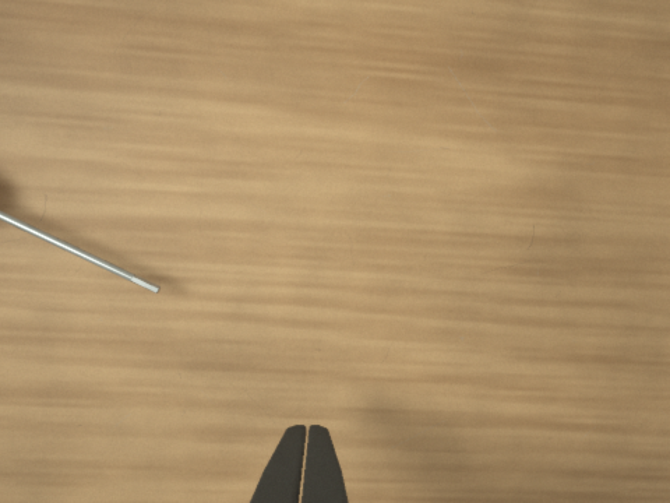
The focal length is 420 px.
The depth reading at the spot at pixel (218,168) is 163 millimetres.
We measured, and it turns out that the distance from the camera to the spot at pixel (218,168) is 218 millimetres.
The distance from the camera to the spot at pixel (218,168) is 218 millimetres.
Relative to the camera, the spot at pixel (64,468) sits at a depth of 220 millimetres.
